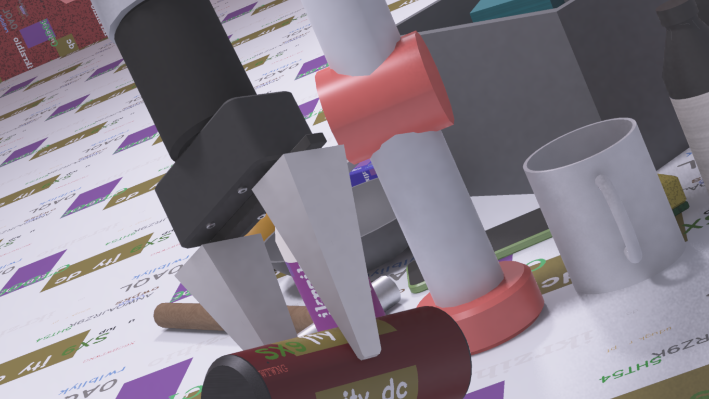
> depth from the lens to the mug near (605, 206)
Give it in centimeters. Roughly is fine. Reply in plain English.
The camera is 133 cm from the mug near (605, 206).
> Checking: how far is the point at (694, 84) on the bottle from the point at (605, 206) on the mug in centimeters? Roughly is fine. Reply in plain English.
~12 cm
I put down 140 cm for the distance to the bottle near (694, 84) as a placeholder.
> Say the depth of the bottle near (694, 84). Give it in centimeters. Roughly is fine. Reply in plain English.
136 cm, roughly.
